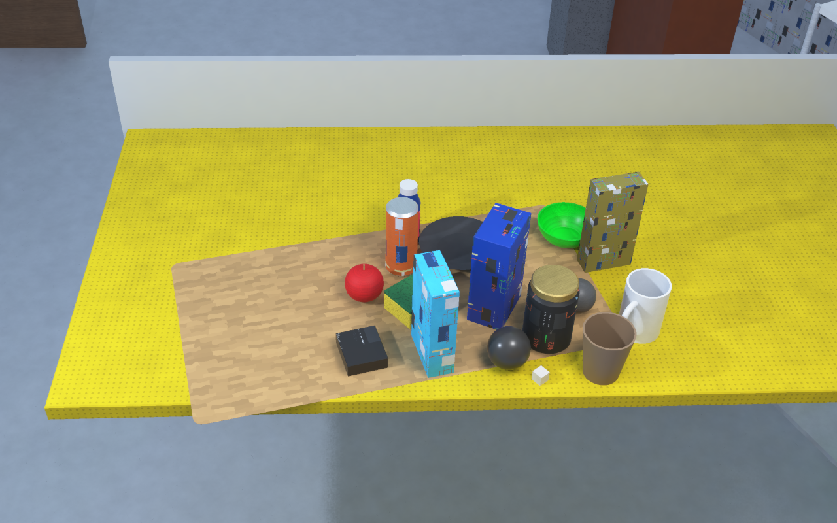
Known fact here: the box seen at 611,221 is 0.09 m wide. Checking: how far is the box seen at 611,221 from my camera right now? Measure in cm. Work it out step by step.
Physical size ≈ 9.0 cm (as stated)
Edge pixels: (584, 217), (638, 226)
Apparent size = √((638 - 584)² + (226 - 217)²) = 55 px
Focal length ≈ 1000 px
Depth = focal length × physical size / apparent size = 1000 × 9.0 / 55 = 163.6 cm
